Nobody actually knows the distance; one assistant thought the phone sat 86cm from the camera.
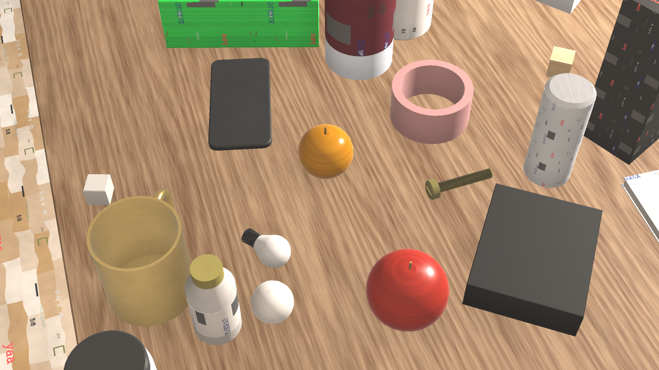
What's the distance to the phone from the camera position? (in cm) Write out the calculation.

Physical size ~ 7.5 cm
Edges: (209, 105), (270, 103)
Size in the image = sqrt((270 - 209)**2 + (105 - 103)**2) = 61 px
Focal length ~ 830 px
Distance from the camera = focal length * physical size / size in the image = 830 * 7.5 / 61 = 102.0 cm
